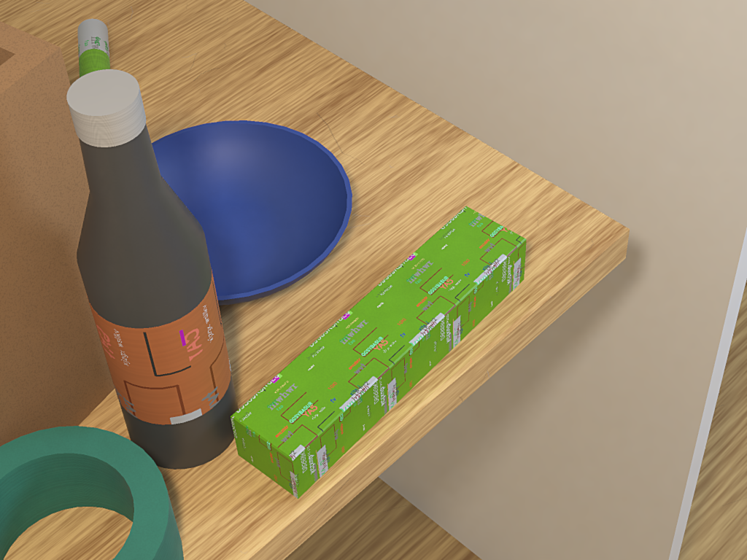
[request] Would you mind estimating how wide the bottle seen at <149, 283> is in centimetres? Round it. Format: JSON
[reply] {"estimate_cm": 6}
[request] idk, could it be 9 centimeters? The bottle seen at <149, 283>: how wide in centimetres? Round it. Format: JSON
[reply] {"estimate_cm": 6}
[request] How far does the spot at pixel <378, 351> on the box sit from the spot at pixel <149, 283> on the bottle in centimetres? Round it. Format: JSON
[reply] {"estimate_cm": 15}
